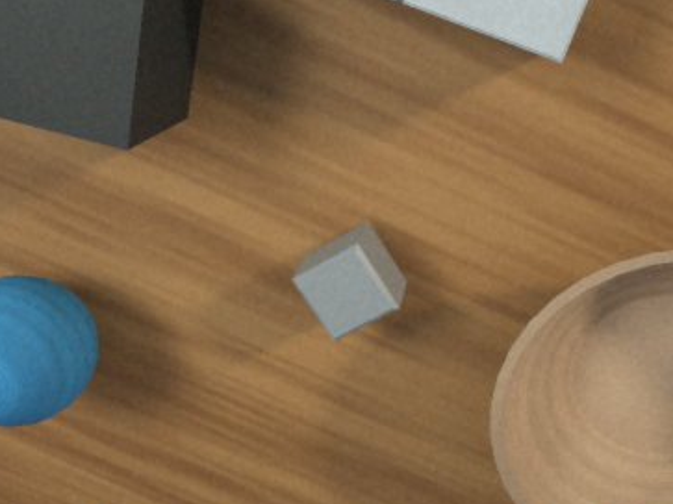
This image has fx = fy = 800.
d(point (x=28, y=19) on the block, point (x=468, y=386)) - 6 inches.
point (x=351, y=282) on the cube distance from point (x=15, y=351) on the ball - 3.5 inches.
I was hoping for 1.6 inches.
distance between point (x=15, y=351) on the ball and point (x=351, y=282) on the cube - 3.5 inches.
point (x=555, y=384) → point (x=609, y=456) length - 1.2 inches.
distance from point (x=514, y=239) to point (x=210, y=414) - 4.4 inches.
